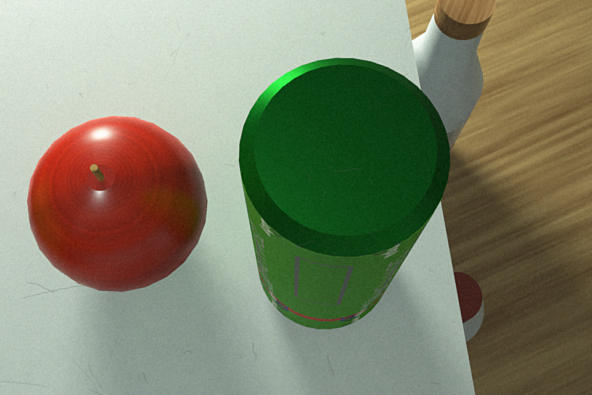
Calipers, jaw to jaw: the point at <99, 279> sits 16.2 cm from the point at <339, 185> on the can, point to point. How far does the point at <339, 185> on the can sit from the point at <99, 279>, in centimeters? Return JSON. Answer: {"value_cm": 16.2}
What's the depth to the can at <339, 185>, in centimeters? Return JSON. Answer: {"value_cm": 24.9}
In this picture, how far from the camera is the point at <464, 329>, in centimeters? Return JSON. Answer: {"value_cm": 64}
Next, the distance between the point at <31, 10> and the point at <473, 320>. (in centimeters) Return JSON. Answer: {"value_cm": 40.8}
